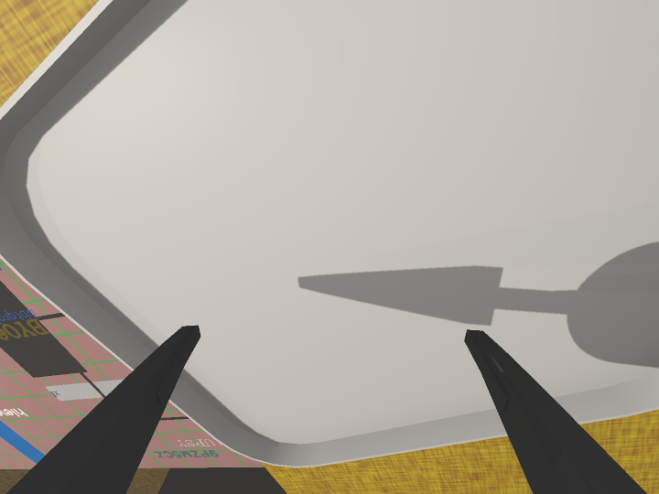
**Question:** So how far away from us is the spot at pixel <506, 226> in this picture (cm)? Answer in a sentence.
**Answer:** The distance from the camera to the spot at pixel <506, 226> is 12.3 cm.

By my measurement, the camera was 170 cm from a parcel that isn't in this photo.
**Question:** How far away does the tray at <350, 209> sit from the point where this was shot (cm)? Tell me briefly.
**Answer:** The scene depth at the tray at <350, 209> is 12.8 cm.

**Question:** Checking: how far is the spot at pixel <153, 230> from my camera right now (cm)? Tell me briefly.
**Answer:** The spot at pixel <153, 230> sits 14.5 cm from the camera.

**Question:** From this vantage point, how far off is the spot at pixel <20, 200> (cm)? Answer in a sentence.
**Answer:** The z-distance from the camera to the spot at pixel <20, 200> is 14.6 cm.

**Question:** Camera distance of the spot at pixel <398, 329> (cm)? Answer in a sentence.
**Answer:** Relative to the camera, the spot at pixel <398, 329> sits at a depth of 15.8 cm.

